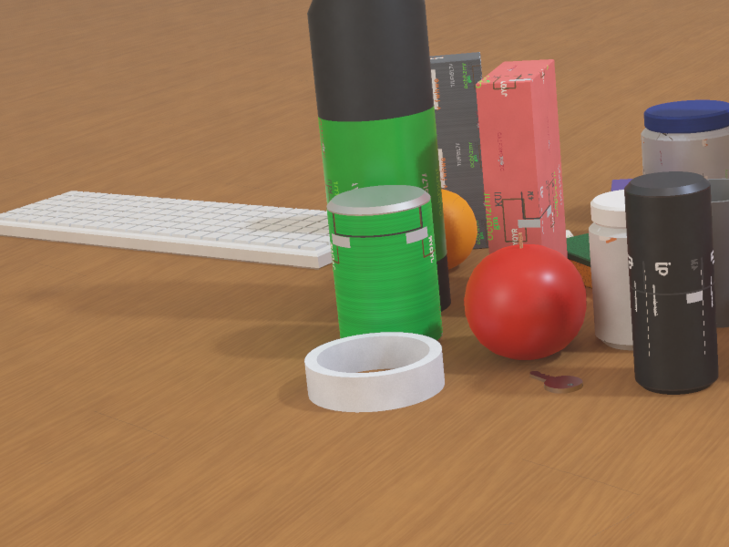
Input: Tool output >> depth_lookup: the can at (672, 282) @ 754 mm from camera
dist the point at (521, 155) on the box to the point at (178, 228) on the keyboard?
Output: 331 mm
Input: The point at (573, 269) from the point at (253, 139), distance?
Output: 706 mm
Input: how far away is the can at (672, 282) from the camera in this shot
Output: 754 mm
